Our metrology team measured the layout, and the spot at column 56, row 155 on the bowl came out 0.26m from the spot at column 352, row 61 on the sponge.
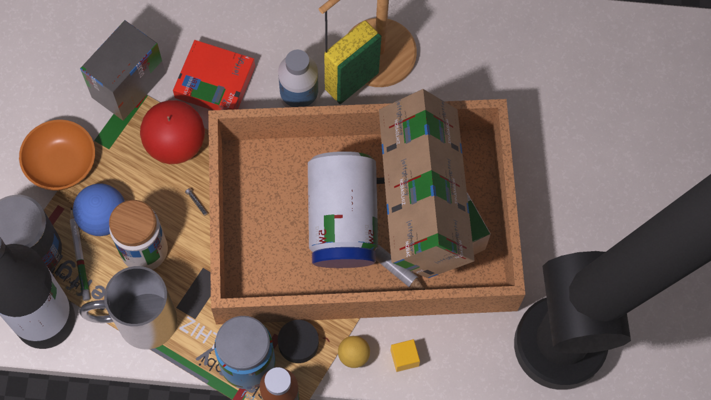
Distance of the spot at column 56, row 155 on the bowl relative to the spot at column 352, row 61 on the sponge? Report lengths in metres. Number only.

0.26

